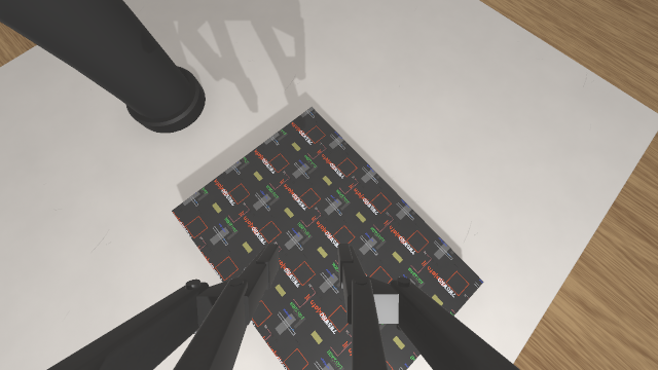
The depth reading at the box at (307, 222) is 25 cm.
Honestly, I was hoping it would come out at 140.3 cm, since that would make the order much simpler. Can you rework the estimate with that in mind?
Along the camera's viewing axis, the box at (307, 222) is 25 cm out.
